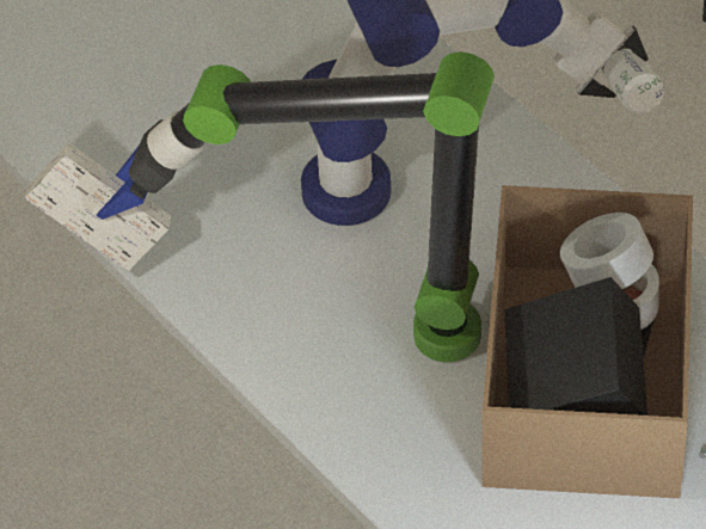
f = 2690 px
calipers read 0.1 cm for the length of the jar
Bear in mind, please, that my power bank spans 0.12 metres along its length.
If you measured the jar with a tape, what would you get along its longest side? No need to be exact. 0.1 cm can't be right. It looks like about 0.1 metres.
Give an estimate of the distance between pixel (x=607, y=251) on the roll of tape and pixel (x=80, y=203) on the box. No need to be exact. 0.7 metres.
